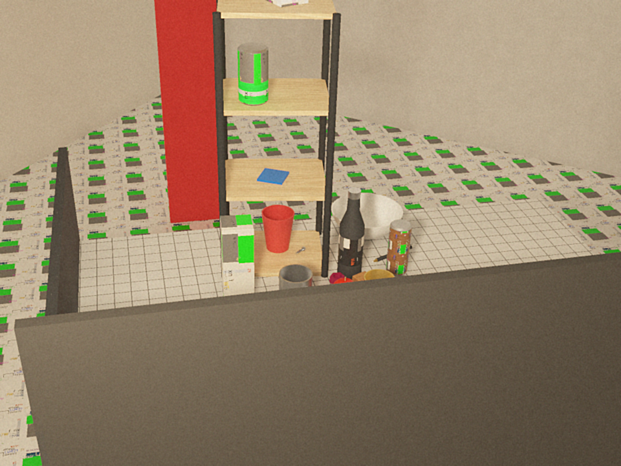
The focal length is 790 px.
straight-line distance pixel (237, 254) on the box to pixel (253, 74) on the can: 394 mm.
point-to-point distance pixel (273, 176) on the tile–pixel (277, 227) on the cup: 135 mm.
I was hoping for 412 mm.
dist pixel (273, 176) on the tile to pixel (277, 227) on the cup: 135 mm.
